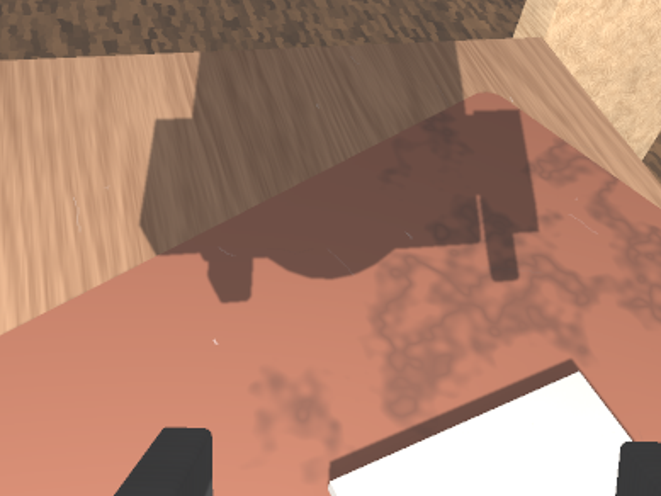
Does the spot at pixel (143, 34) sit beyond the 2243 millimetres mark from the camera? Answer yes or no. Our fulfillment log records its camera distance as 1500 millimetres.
No

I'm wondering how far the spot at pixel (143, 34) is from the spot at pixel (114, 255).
1404 millimetres

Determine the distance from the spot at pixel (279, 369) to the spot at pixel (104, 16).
1514 millimetres

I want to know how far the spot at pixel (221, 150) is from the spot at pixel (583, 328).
145 millimetres

